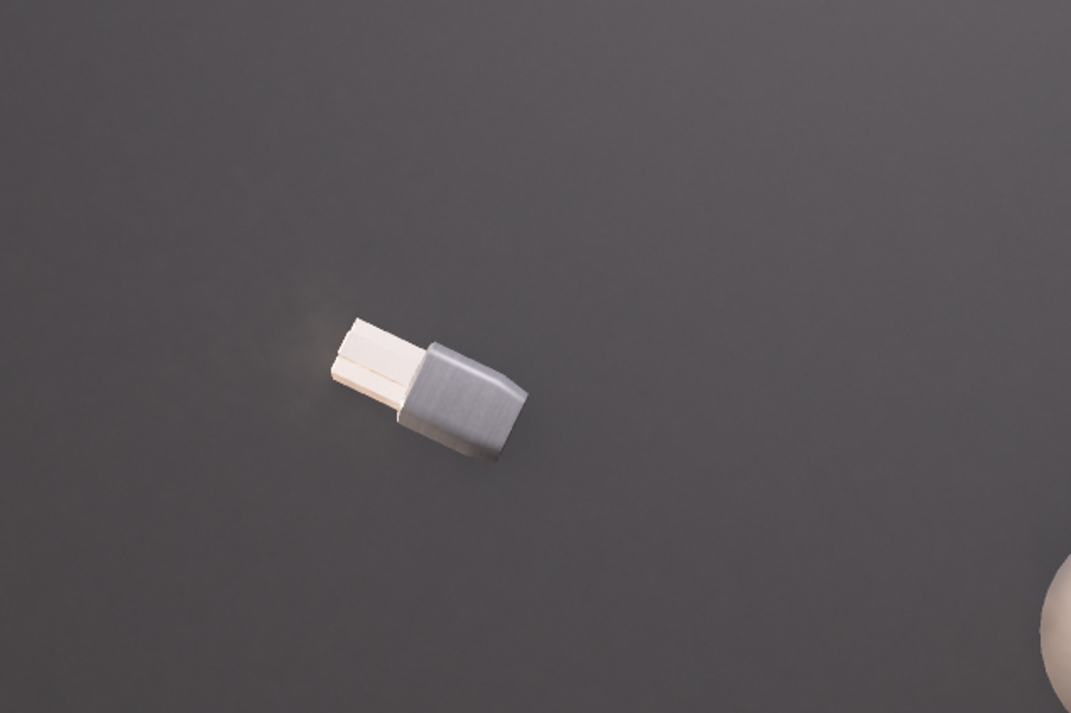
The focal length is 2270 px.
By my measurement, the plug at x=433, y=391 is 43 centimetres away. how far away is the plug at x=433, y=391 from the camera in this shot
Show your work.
Depth ≈ 43.0 cm (from the question)
Answer: 43.0 cm
